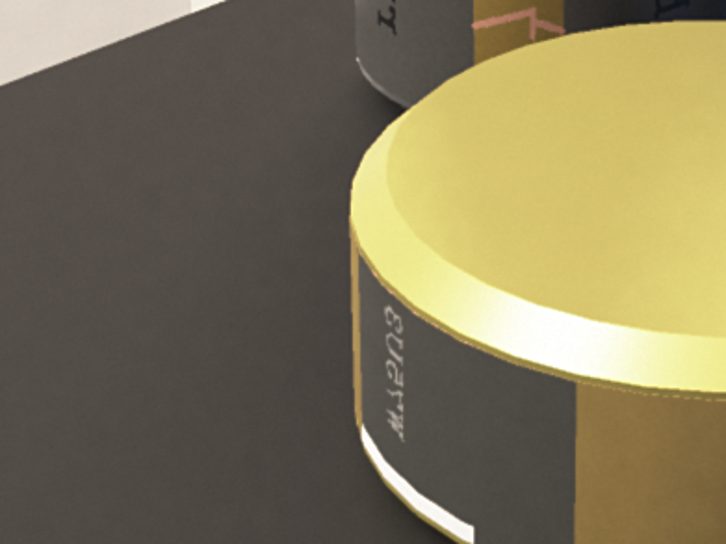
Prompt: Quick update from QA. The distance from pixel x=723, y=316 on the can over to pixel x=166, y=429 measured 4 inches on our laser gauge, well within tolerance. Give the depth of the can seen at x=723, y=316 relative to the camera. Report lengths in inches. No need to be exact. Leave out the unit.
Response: 17

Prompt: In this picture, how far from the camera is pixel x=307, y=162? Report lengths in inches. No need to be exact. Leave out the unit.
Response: 22

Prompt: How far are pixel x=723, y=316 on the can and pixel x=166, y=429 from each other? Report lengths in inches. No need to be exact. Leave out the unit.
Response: 4

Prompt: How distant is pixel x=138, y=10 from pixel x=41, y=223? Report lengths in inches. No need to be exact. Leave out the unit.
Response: 156

